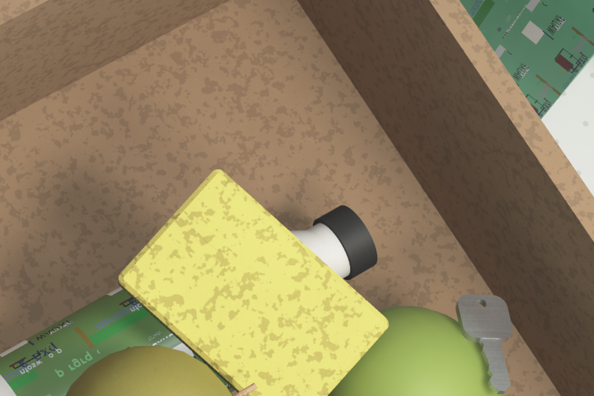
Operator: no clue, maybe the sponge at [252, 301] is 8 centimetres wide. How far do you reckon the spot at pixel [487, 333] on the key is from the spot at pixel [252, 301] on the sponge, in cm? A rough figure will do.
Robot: Approximately 10 centimetres
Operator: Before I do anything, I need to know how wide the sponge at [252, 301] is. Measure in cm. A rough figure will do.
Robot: Approximately 6 centimetres
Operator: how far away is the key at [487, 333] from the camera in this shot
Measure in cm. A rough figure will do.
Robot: Approximately 94 centimetres
